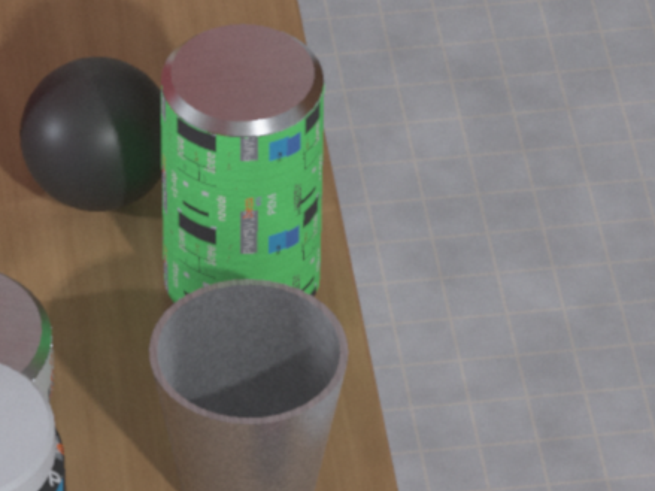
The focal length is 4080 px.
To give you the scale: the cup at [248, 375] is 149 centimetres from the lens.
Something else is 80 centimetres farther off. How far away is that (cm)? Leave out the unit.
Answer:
229
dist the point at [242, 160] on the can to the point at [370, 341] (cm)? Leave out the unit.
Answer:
89
